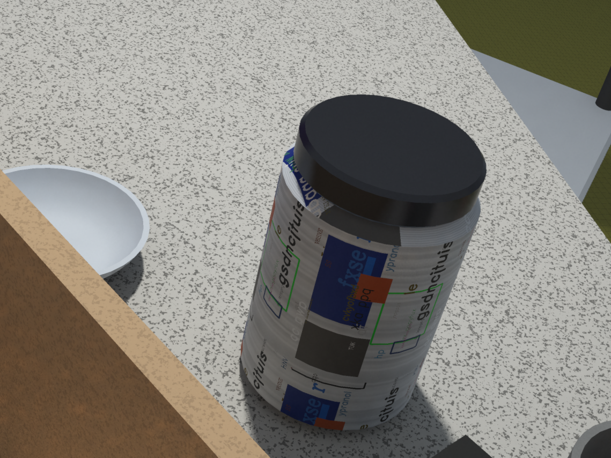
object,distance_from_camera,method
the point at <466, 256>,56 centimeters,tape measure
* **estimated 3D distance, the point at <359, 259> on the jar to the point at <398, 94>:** 35.2 centimeters
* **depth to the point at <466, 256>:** 56 centimeters
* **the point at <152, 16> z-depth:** 72.2 centimeters
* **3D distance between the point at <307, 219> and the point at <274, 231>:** 2.7 centimeters
